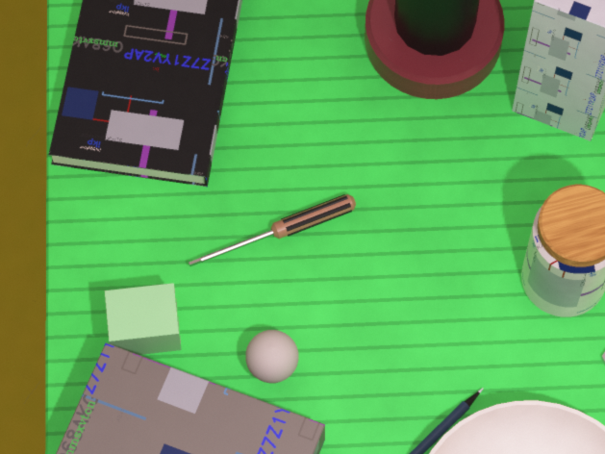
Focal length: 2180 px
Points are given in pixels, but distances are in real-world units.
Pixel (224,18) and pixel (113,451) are 0.37 metres apart.
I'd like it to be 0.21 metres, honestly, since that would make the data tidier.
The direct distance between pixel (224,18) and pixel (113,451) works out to 0.37 metres.
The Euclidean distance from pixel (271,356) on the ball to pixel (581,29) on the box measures 0.33 metres.
